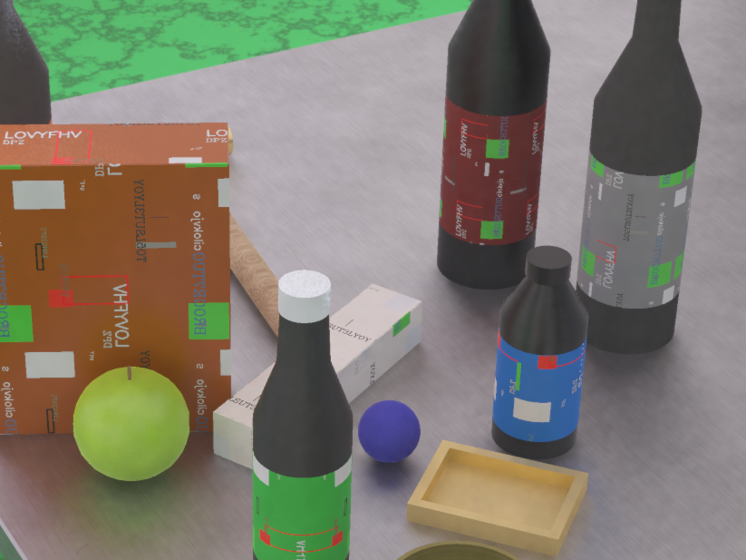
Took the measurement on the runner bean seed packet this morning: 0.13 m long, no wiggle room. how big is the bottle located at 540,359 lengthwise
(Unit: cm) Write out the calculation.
Distance ≈ 144.6 cm
Edge pixels: (533, 459), (549, 246)
Apparent span = √((549 - 533)² + (459 - 246)²) = 214 px
Focal length ≈ 2140 px
Actual span = distance × apparent span / focal length = 144.6 × 214 / 2140 = 14.5 cm
